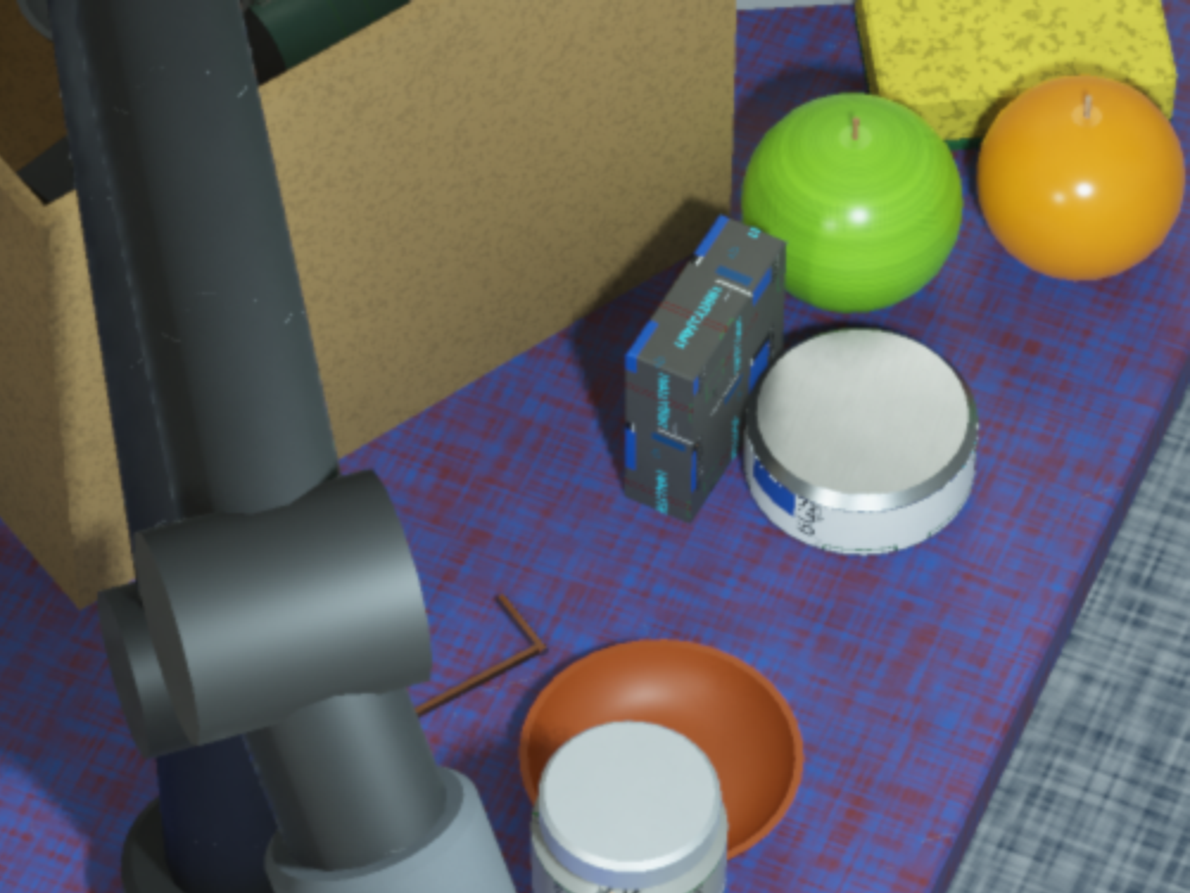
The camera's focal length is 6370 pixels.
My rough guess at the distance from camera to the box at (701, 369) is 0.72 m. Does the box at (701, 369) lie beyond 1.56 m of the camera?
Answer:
Yes.
